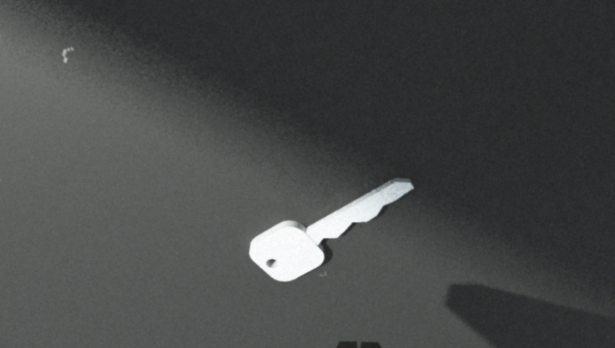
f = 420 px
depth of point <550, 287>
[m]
0.141 metres.
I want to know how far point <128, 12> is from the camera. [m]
0.092 metres.
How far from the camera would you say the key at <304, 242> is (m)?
0.124 metres.
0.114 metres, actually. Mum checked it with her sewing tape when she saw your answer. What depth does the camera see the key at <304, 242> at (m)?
0.114 metres.
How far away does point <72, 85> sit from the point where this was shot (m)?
0.092 metres.
